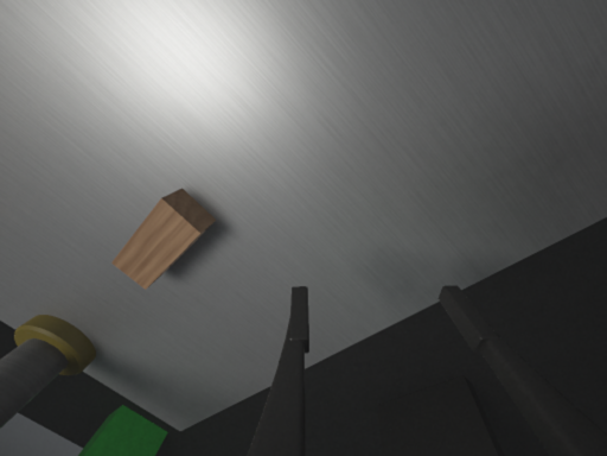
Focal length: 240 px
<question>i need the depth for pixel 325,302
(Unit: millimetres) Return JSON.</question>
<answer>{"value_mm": 214}</answer>
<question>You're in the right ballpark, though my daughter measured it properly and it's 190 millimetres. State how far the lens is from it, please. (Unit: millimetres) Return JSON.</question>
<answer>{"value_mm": 190}</answer>
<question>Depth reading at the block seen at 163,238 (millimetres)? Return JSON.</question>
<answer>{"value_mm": 161}</answer>
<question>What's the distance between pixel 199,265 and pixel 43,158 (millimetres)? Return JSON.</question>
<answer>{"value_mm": 133}</answer>
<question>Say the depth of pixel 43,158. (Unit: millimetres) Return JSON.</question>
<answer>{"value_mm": 174}</answer>
